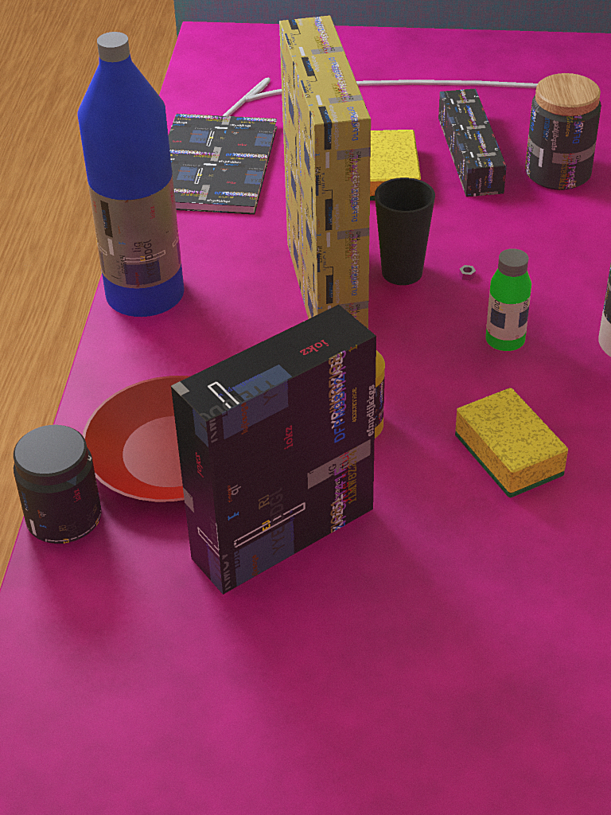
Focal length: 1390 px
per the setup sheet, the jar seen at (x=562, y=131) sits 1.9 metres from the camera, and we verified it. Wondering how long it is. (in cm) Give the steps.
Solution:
Depth = 190.0 cm (from the question)
Endpoints: (554, 188), (571, 73)
Size in the image = sqrt((571 - 554)**2 + (188 - 73)**2) = 116 px
Real size = depth * size in the image / focal length = 190.0 * 116 / 1390 = 15.9 cm
